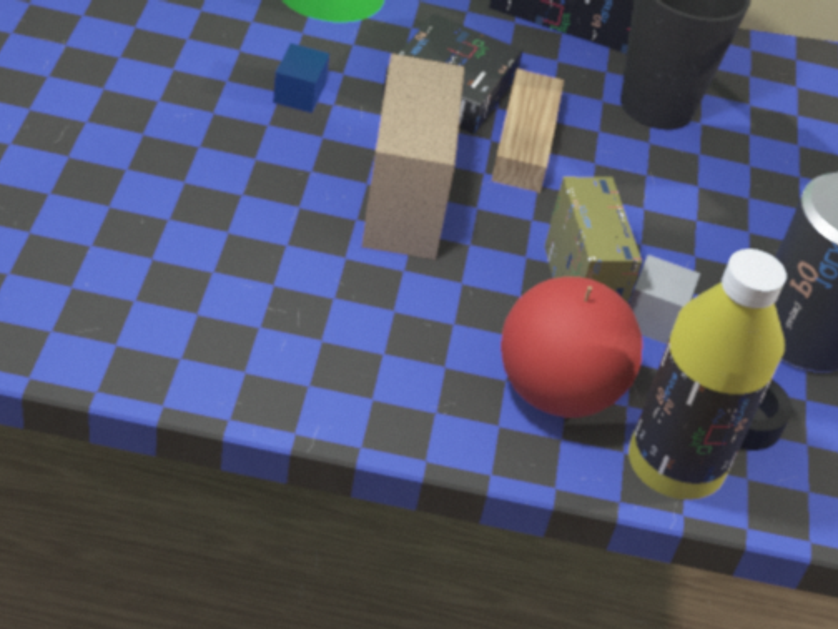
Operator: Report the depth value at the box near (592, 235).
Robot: 914 millimetres.
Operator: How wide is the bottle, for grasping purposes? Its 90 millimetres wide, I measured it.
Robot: 90 millimetres.
